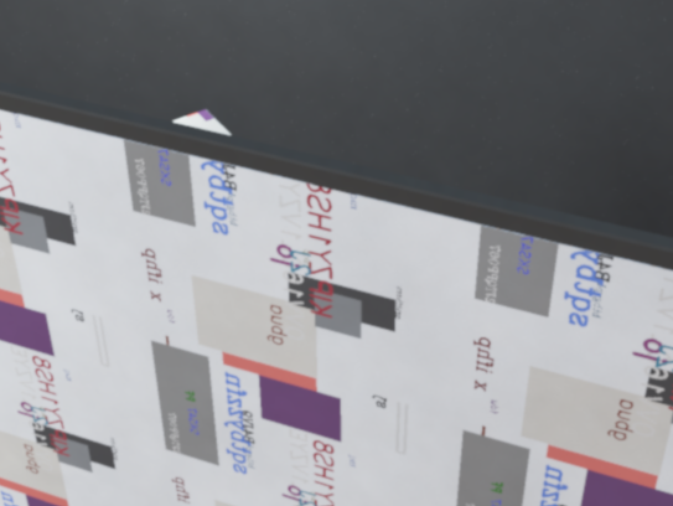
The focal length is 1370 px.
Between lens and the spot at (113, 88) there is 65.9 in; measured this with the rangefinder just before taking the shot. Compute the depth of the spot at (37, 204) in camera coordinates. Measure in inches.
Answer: 23.9 in.
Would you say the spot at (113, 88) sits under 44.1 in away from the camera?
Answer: No.
